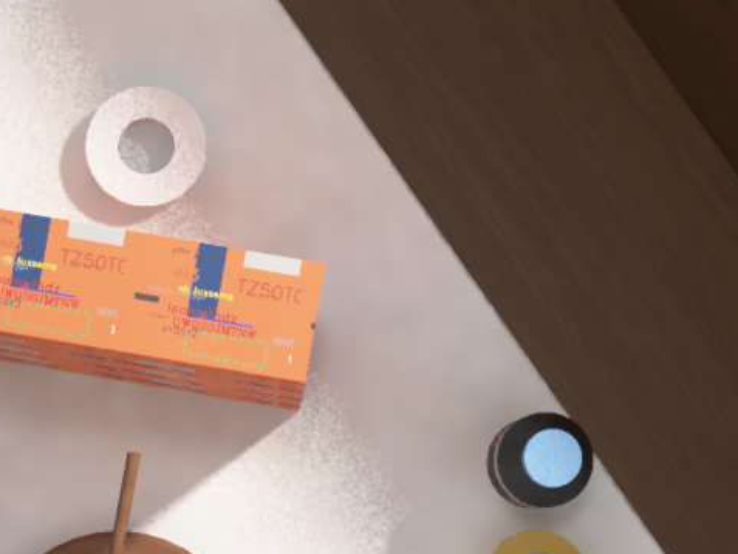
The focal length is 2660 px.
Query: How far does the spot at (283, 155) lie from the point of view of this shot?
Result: 1.51 m
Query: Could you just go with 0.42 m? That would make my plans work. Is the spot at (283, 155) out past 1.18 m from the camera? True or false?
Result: True
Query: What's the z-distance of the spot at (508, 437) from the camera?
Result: 1.42 m
